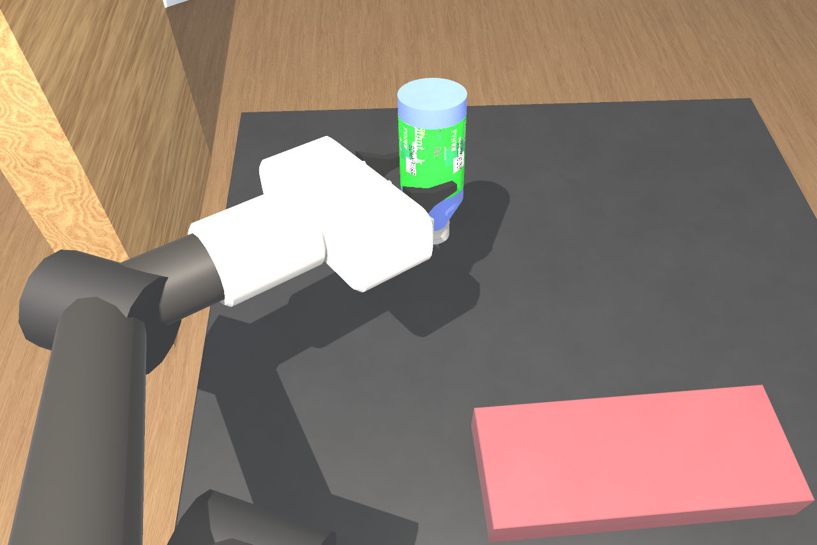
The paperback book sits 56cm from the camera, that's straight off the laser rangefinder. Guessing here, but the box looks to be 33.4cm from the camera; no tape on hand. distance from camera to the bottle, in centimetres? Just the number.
50.4
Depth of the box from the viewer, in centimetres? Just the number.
55.2
